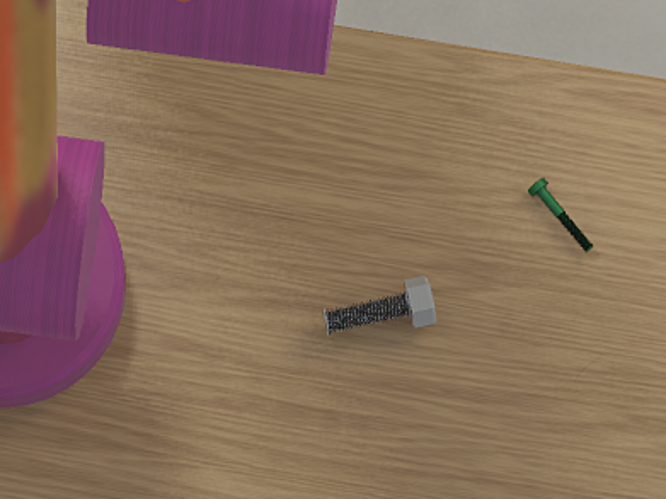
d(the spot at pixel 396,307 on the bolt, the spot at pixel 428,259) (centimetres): 3
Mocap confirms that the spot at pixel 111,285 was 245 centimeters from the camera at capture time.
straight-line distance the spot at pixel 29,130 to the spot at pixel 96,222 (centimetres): 16
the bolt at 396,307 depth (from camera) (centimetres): 247
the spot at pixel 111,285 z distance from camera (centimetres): 245
